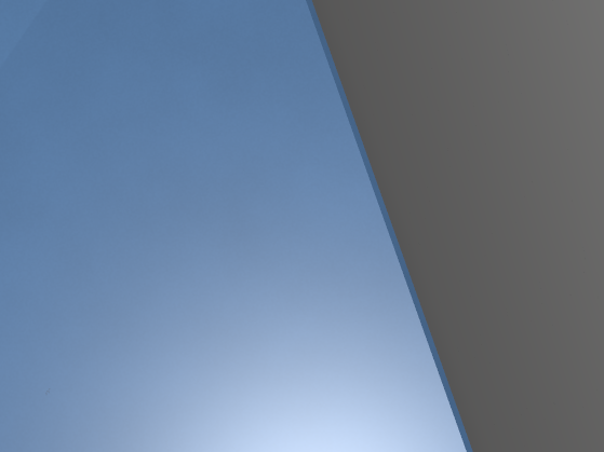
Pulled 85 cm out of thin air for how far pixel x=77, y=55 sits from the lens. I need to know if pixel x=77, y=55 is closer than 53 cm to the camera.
yes

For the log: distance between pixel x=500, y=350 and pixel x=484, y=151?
Roughly 19.1 cm.

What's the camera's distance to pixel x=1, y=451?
Roughly 42.6 cm from the viewpoint.

